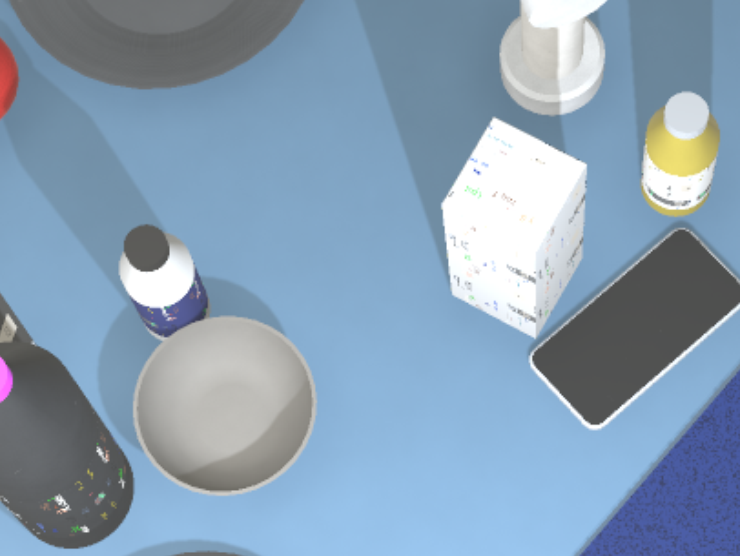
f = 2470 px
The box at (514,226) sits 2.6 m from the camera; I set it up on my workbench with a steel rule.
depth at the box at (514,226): 2.6 m
